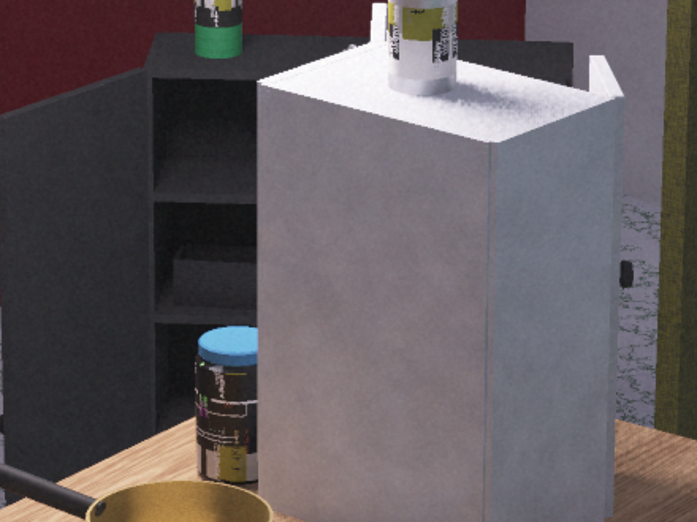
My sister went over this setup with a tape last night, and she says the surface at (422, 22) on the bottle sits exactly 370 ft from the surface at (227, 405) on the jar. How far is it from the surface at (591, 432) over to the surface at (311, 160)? 1.2 ft
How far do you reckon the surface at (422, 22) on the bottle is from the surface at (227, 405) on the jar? I think there's been a mix-up: it looks like 1.5 ft, not 370 ft.
